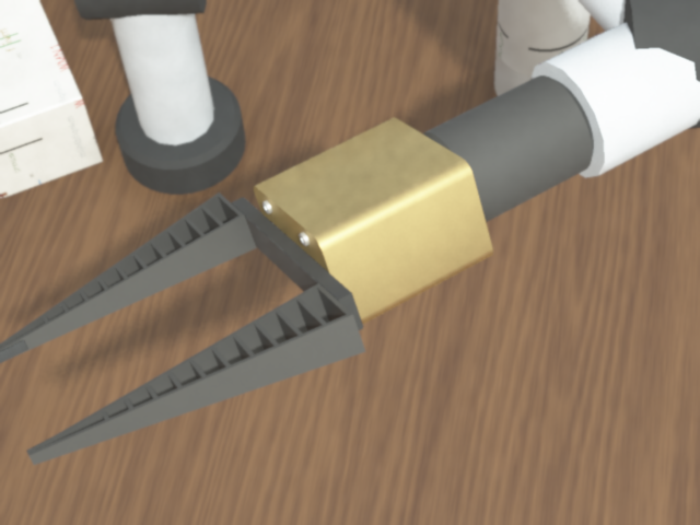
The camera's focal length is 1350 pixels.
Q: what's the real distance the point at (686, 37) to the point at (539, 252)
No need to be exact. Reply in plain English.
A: About 36 cm.
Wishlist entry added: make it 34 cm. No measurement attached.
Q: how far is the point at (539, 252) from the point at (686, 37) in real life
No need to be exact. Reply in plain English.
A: I get 36 cm.
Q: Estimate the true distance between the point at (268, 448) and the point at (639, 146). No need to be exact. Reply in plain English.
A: Around 35 cm, point to point.
